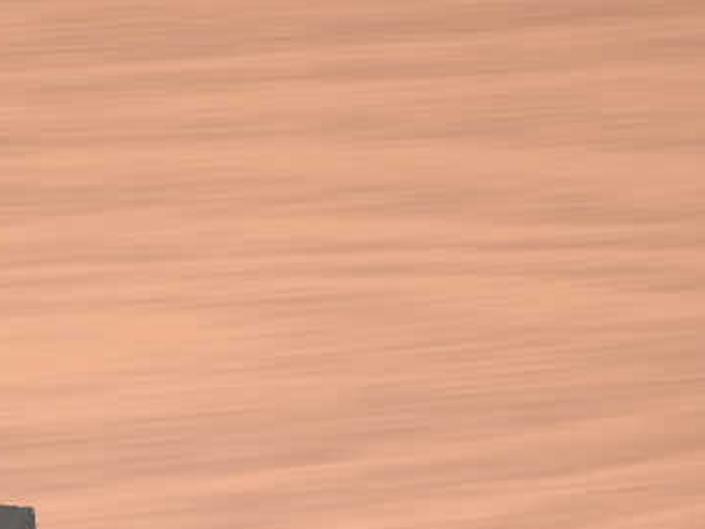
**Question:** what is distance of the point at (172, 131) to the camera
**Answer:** About 10 inches.

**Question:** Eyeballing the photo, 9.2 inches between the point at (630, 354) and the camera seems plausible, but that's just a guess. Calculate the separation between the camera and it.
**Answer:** About 9.4 inches.

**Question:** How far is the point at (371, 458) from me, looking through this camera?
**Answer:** About 8.9 inches.

